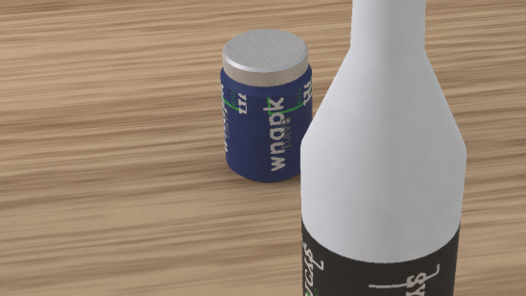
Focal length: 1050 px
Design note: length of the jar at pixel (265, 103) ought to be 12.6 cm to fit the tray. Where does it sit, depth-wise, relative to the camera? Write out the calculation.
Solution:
Actual span ≈ 11.0 cm
Edges: (264, 29), (268, 181)
Apparent span = √((268 − 264)² + (181 − 29)²) = 152 px
Distance = focal length × actual span / apparent span = 1050 × 11.0 / 152 = 76.0 cm
